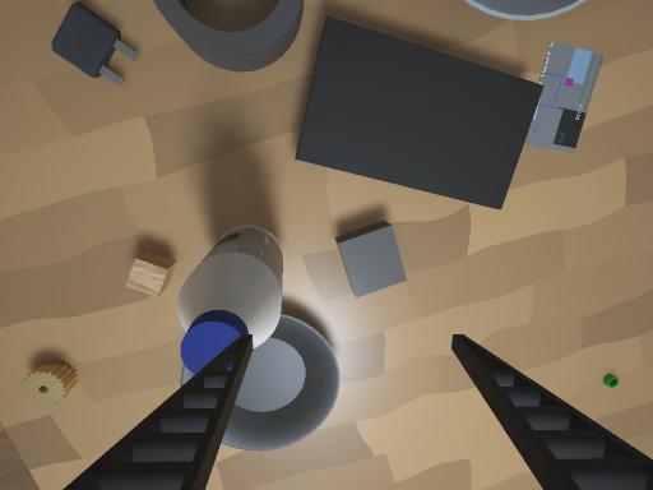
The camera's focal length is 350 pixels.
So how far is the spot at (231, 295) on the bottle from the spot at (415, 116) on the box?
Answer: 0.199 m
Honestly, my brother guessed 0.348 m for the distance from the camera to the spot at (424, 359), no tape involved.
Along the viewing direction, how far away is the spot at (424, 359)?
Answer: 0.365 m
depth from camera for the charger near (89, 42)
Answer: 0.256 m
